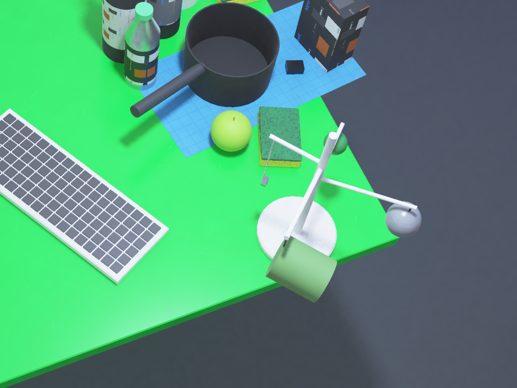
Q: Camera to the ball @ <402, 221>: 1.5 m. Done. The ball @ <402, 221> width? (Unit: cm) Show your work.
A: Depth = 150.0 cm (given)
Opposite edges: (385, 218), (420, 225)
Apparent size = sqrt((420 - 385)**2 + (225 - 218)**2) = 36 px
Focal length ~ 970 px
Actual size = depth * apparent size / focal length = 150.0 * 36 / 970 = 5.6 cm
